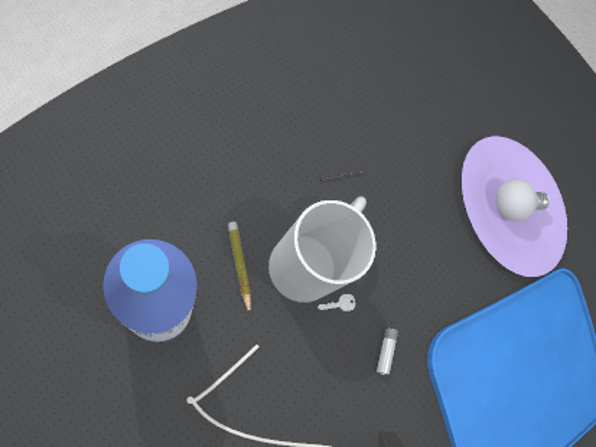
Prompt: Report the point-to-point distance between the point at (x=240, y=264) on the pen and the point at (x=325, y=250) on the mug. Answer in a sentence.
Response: The Euclidean distance from the point at (x=240, y=264) on the pen to the point at (x=325, y=250) on the mug measures 0.098 m.

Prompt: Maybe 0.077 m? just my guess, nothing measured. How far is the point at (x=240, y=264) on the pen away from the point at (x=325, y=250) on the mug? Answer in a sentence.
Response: Taking depth into account, the point at (x=240, y=264) on the pen and the point at (x=325, y=250) on the mug are 0.098 m apart.

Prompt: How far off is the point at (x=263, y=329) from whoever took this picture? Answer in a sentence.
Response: Measured from the camera, the point at (x=263, y=329) is 0.443 m away.

